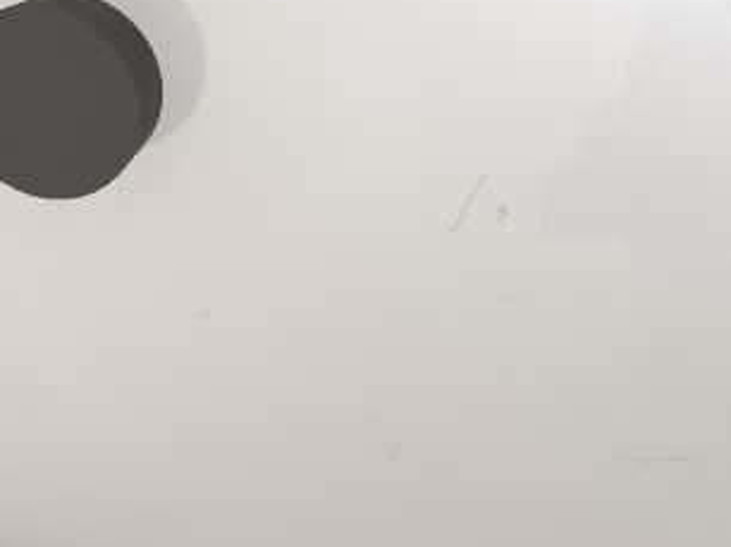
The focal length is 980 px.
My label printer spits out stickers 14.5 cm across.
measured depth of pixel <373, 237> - 21.9 cm
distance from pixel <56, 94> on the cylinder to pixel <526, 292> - 10.6 cm
